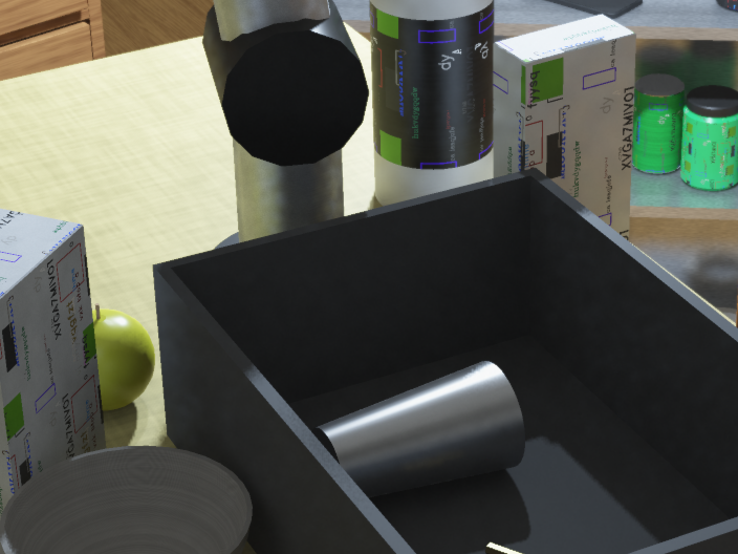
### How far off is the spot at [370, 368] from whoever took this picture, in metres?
around 1.41 meters

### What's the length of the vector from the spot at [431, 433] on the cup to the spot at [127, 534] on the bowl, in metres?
around 0.18 meters

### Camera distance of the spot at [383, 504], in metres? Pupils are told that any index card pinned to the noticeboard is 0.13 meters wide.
around 1.29 meters

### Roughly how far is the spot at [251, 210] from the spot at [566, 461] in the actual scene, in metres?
around 0.27 meters

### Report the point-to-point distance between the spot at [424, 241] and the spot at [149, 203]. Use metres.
around 0.32 meters

